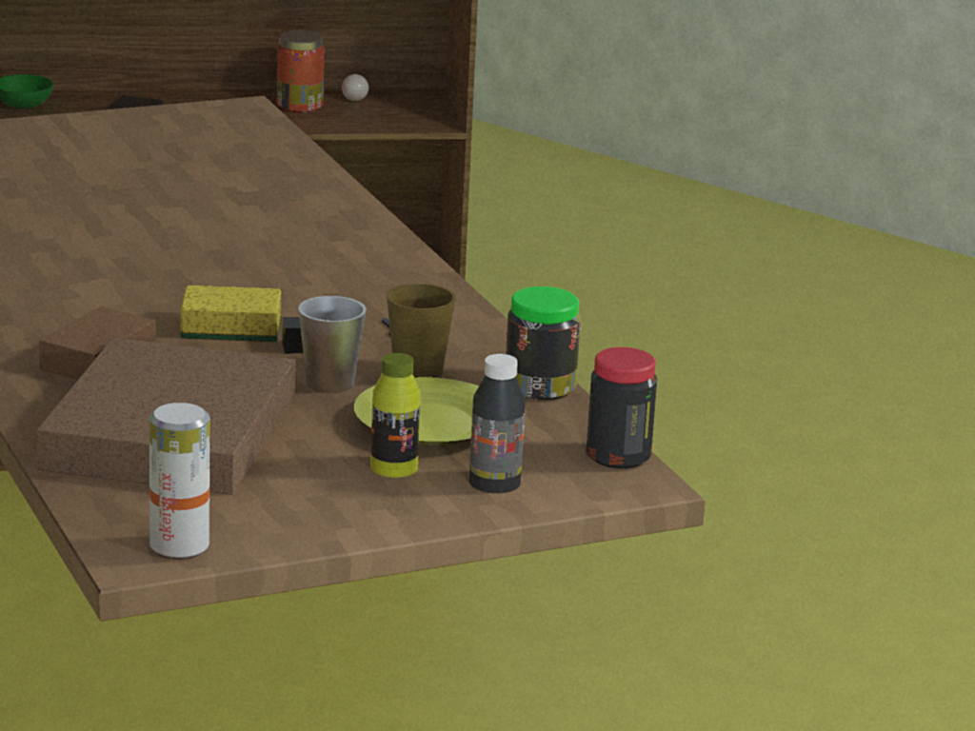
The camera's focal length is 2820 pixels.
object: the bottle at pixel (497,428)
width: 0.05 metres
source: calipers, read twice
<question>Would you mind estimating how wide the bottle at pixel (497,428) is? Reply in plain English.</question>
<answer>It's 0.05 metres, as stated.</answer>
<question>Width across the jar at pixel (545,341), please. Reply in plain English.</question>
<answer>0.07 metres wide.</answer>
